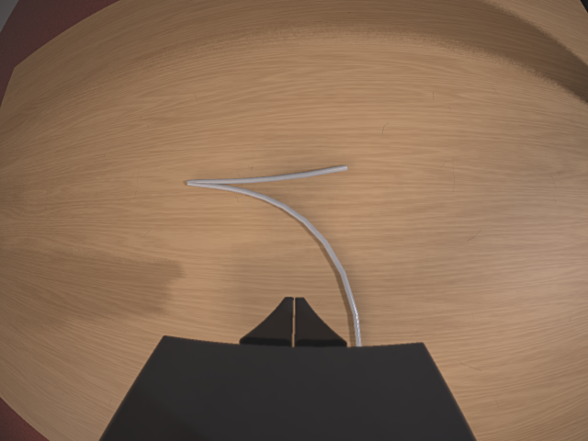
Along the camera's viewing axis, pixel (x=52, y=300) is 27 cm out.
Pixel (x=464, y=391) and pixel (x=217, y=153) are 30.4 cm apart.
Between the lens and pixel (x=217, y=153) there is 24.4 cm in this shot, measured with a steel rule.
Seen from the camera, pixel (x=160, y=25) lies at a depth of 27.9 cm.
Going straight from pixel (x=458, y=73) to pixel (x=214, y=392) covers 29.3 cm.
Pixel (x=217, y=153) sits 24.4 cm from the camera.
